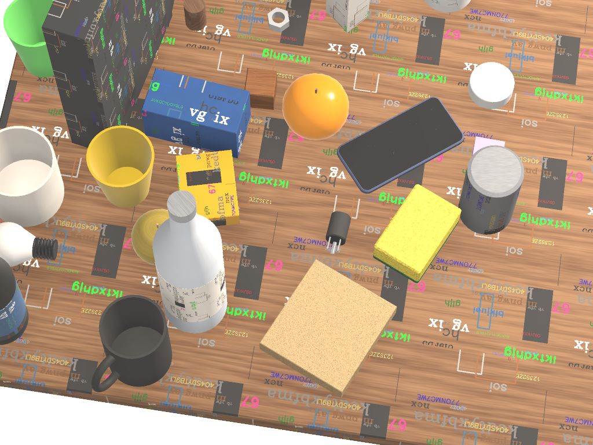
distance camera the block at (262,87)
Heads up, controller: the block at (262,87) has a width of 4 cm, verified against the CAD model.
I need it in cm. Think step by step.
True size ≈ 4.0 cm, as given
Edge pixels: (245, 87), (275, 90)
Size in pixels = √((275 − 245)² + (90 − 87)²) = 30 px
Focal length ≈ 1760 px
Depth = focal length × true size ÷ size in pixels = 1760 × 4.0 ÷ 30 = 234.7 cm
